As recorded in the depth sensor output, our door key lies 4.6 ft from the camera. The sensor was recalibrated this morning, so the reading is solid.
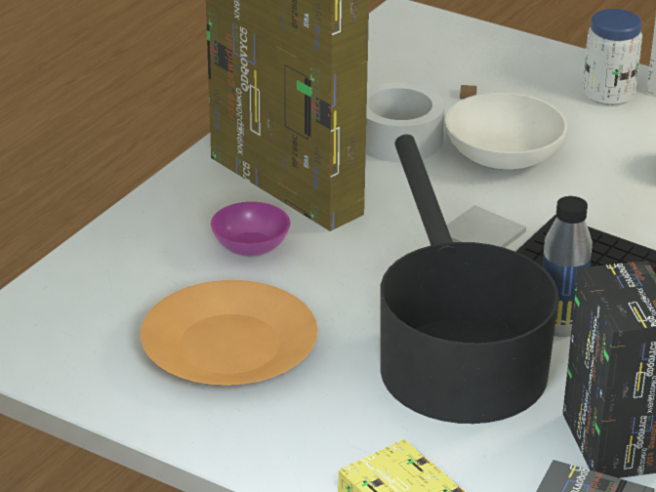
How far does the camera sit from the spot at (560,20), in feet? 14.3
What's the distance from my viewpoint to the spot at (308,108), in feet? 6.3
